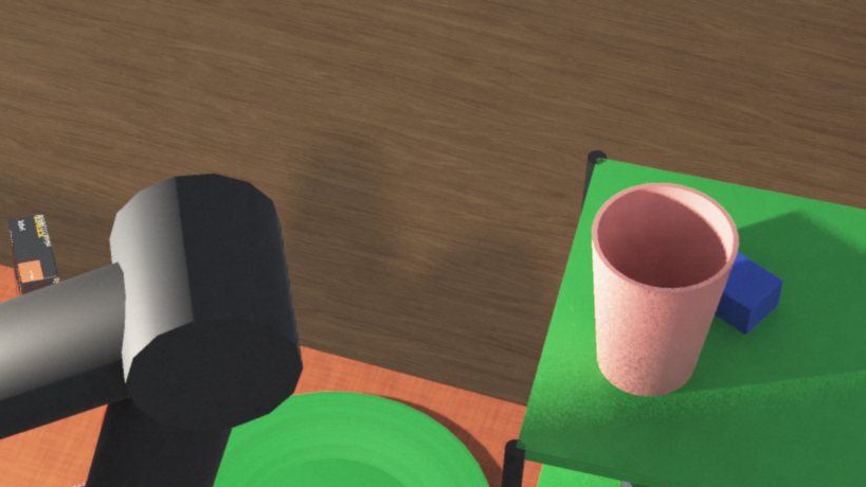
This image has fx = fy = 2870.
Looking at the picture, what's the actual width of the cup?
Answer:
The cup: about 7cm.
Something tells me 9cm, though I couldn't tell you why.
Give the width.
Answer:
Looks like 7cm.
